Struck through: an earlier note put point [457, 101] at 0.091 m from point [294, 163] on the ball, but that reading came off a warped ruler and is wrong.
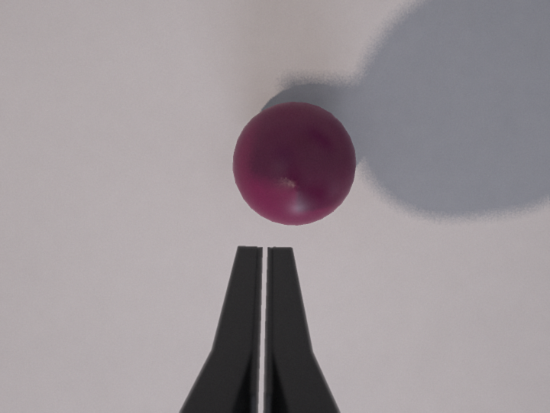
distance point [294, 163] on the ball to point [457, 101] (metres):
0.071
